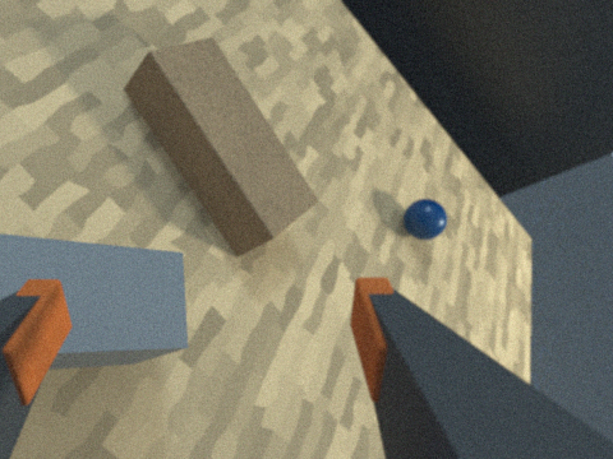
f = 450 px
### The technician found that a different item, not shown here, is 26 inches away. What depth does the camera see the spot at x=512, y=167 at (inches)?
32 inches

